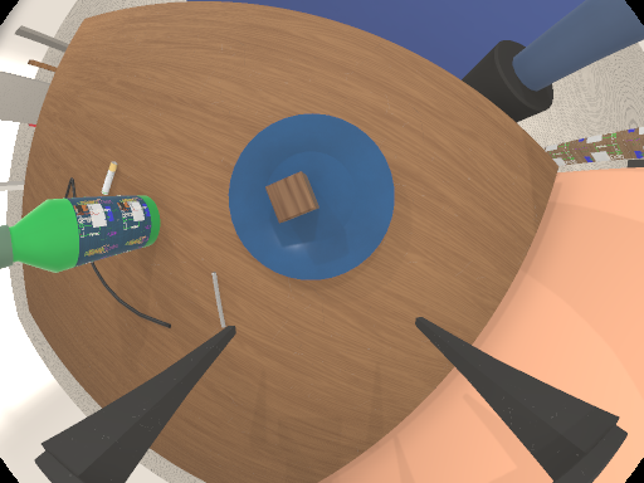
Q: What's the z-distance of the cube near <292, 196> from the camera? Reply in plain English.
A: The range from the camera to the cube near <292, 196> is 174 millimeters.
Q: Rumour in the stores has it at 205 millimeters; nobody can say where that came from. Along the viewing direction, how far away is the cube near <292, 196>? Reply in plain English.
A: The scene depth at the cube near <292, 196> is 174 millimeters.
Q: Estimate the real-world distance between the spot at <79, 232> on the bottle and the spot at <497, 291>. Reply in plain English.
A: The Euclidean distance from the spot at <79, 232> on the bottle to the spot at <497, 291> measures 388 millimeters.
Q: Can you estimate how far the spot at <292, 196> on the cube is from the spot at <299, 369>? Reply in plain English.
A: From the spot at <292, 196> on the cube to the spot at <299, 369> it is 183 millimeters.
